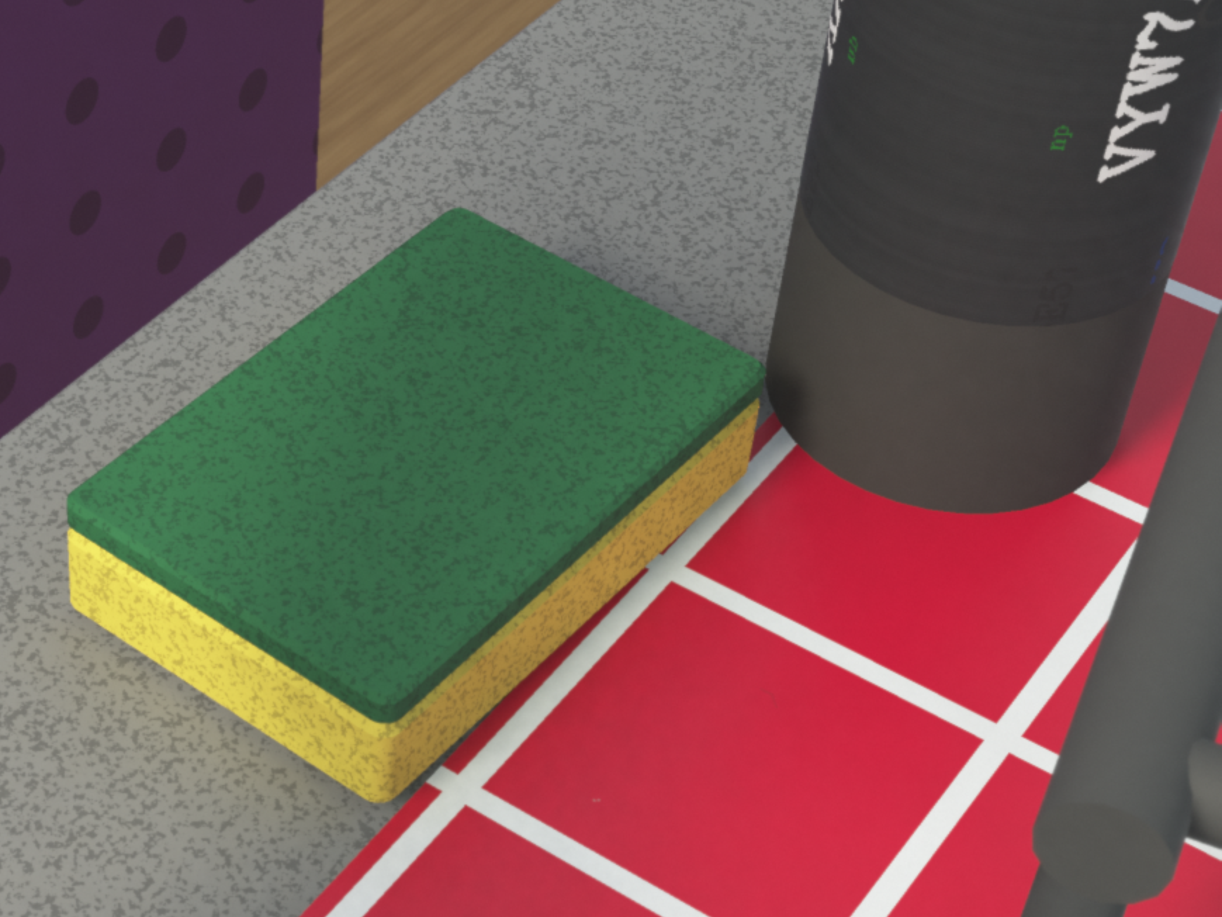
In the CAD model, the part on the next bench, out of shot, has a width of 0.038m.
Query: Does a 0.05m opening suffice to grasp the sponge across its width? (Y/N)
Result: N
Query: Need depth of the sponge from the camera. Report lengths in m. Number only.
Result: 0.423
